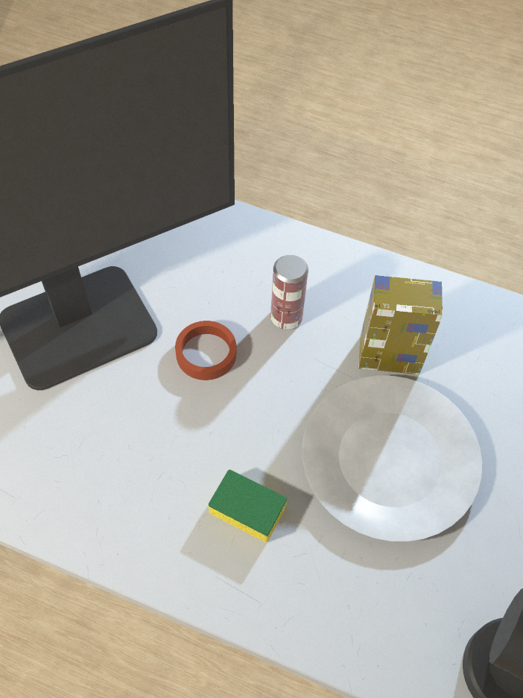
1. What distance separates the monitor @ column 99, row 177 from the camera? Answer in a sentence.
Measured from the camera, the monitor @ column 99, row 177 is 1027mm away.
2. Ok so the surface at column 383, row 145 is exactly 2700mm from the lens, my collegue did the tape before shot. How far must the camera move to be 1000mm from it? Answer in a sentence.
It works out to 1700mm.
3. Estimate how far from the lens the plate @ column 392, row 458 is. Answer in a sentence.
The plate @ column 392, row 458 has a depth from the camera of 1131mm.
